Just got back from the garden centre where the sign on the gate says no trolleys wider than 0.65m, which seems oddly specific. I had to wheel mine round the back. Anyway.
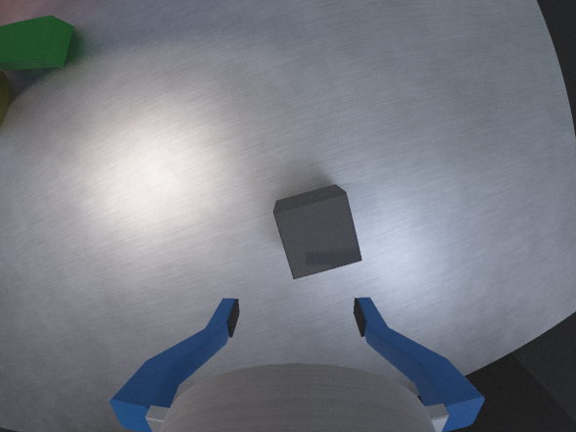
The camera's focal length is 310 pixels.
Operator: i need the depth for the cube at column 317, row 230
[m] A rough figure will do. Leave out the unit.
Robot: 0.22
